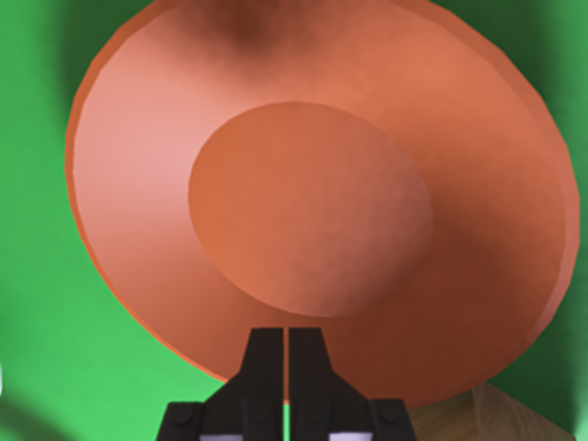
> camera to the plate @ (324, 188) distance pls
About 13.2 centimetres.
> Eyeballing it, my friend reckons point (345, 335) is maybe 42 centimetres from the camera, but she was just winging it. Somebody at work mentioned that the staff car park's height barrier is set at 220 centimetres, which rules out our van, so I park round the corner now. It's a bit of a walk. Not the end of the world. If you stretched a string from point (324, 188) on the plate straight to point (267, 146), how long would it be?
They're about 2.3 centimetres apart.
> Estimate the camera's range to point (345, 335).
Maybe 16 centimetres.
